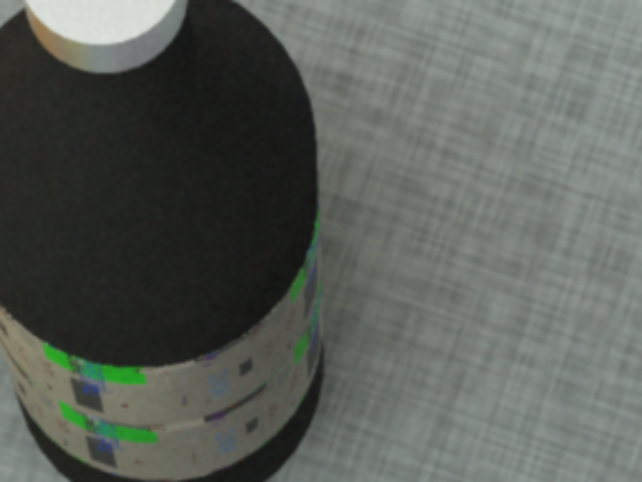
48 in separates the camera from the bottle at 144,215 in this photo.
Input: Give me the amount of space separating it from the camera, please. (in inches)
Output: 48 in.
